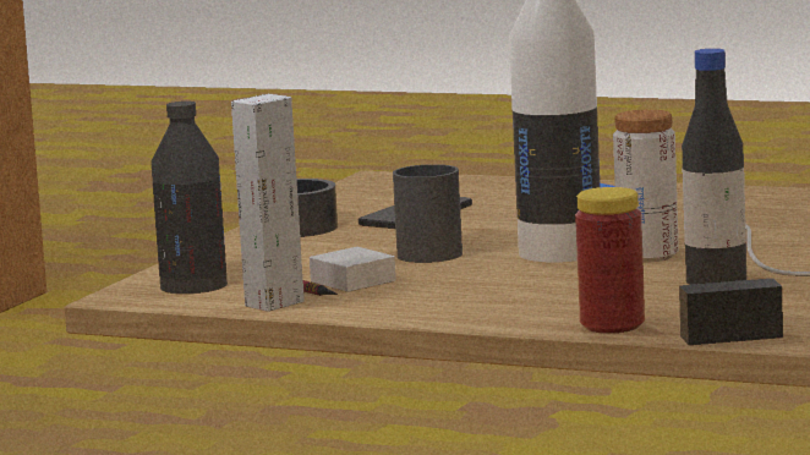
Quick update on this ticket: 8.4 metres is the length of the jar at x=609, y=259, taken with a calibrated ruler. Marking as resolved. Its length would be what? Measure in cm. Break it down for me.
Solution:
8.4 metres can't be right, so I'll go by the picture.
Depth ~ 253.6 cm
Edge pixels: (607, 187), (612, 332)
Size in the image = sqrt((612 - 607)**2 + (332 - 187)**2) = 145 px
Focal length ~ 2740 px
Actual size = depth * size in the image / focal length = 253.6 * 145 / 2740 = 13.4 cm
